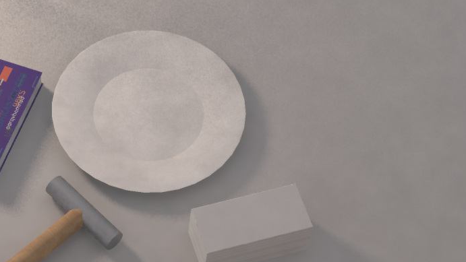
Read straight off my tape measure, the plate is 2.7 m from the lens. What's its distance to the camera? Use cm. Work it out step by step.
Depth ≈ 270.0 cm (given)
No estimate is needed, so the answer is 270.0 cm.
